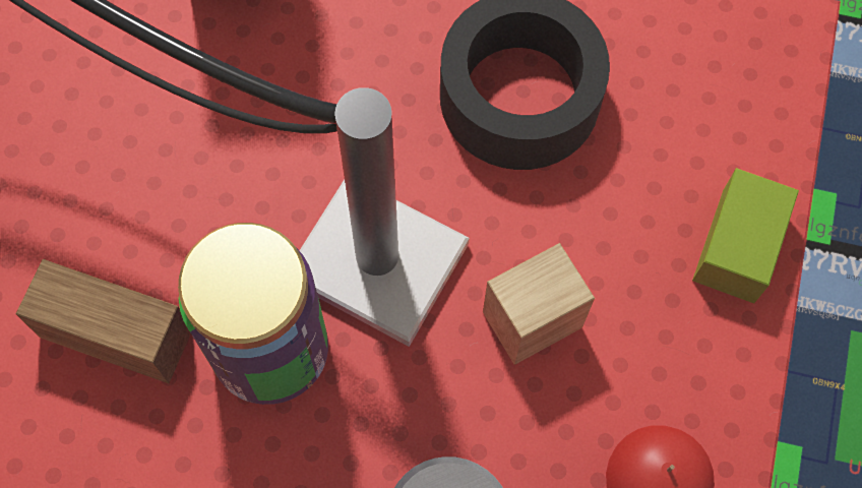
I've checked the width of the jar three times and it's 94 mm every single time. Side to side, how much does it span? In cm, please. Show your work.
Actual span ≈ 9.4 cm, as given
No estimate is needed, so the answer is 9.4 cm.
